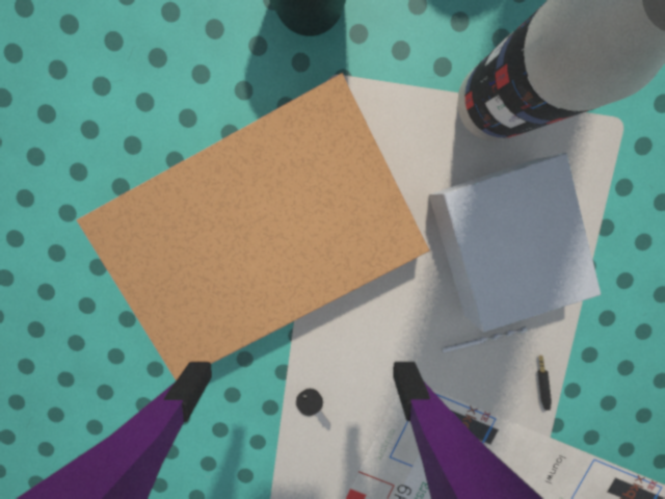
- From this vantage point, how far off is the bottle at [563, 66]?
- 0.163 m.
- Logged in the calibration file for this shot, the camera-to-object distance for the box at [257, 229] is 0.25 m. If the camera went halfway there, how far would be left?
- 0.125 m.
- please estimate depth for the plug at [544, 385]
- 0.295 m.
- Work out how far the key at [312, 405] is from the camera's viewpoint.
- 0.3 m.
